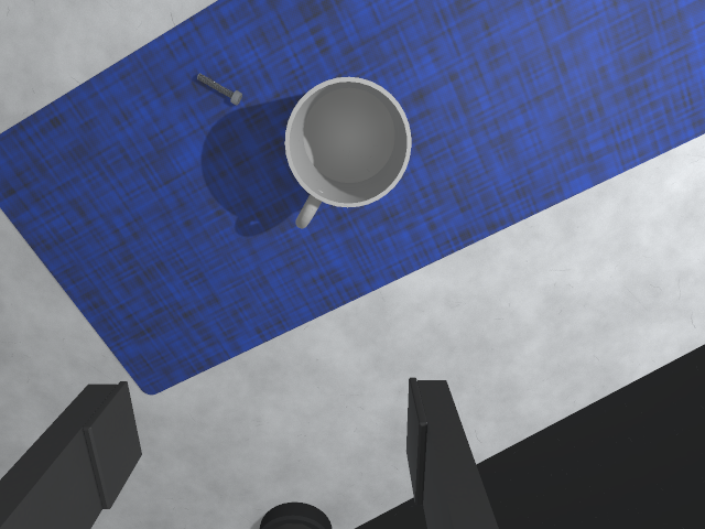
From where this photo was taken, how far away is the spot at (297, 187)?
The spot at (297, 187) sits about 429 mm away.
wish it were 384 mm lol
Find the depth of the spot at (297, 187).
It's 429 mm away.
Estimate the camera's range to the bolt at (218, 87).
It's about 393 mm away.
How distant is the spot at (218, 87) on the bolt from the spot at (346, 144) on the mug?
approx 120 mm
